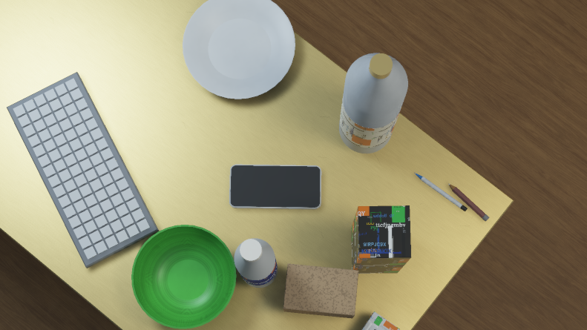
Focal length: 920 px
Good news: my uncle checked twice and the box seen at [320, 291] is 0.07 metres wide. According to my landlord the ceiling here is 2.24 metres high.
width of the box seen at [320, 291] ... 0.07 metres.
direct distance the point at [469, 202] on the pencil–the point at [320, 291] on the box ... 0.28 metres.
